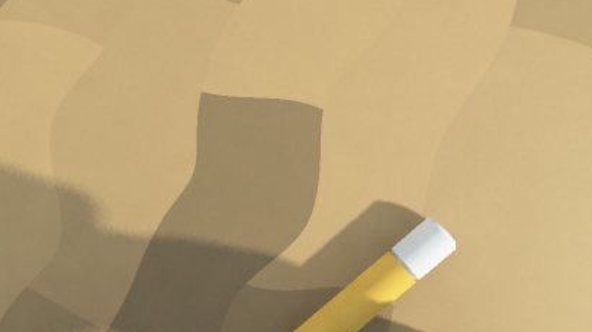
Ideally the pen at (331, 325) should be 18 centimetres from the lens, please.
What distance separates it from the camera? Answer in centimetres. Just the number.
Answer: 14.6
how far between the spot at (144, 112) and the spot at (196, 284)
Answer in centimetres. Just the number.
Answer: 4.7
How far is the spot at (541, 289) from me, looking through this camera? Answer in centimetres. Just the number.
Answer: 15.8
